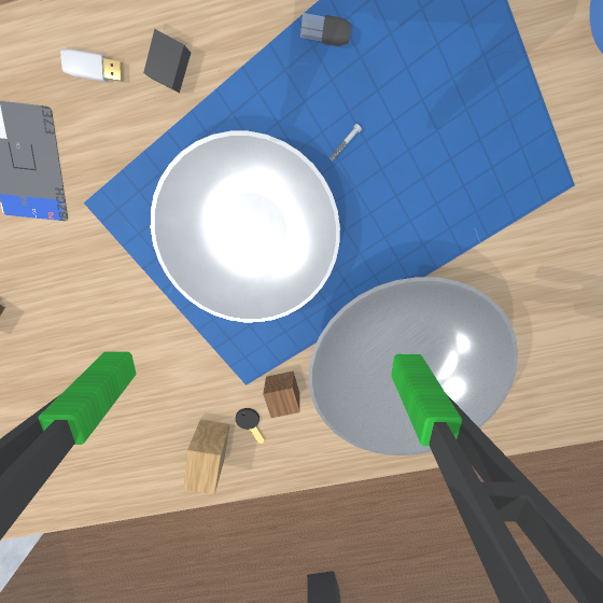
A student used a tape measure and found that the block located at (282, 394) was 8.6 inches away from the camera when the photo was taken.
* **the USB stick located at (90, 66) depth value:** 6.5 inches
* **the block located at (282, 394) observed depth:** 8.6 inches
